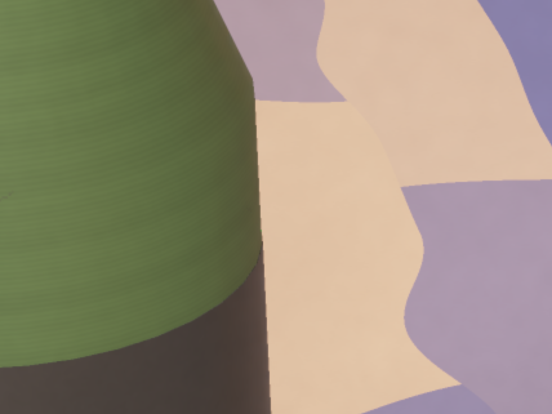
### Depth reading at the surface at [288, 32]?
I'd estimate 78.1 centimeters.

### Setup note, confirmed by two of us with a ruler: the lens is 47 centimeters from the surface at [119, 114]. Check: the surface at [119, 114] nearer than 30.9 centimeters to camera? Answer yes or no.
No.

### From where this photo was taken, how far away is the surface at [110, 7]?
The depth is 47 centimeters.

